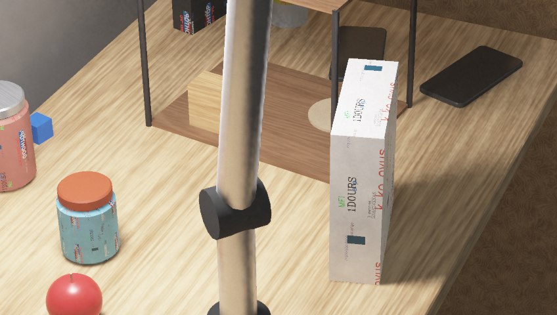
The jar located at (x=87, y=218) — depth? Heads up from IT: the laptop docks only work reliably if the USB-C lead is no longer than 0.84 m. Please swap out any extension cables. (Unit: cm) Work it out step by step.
Actual span ≈ 11.0 cm
Edges: (82, 171), (93, 263)
Apparent span = √((93 − 82)² + (263 − 171)²) = 93 px
Focal length ≈ 1440 px
Distance = focal length × actual span / apparent span = 1440 × 11.0 / 93 = 170.3 cm
